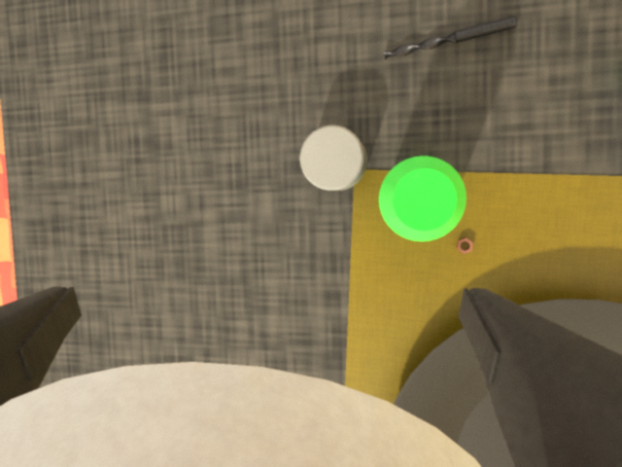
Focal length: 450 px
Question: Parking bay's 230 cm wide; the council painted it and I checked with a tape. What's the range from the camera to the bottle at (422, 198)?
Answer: around 21.9 cm

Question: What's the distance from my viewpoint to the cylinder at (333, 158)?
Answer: around 29.7 cm

